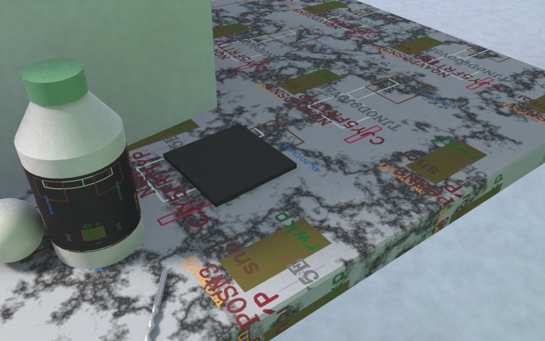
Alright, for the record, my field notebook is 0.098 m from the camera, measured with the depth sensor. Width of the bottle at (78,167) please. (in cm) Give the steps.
Distance ~ 26.2 cm
Opposite edges: (28, 180), (126, 143)
Size in the image = sqrt((126 - 28)**2 + (180 - 143)**2) = 105 px
Focal length ~ 460 px
Real size = distance * size in the image / focal length = 26.2 * 105 / 460 = 6.0 cm
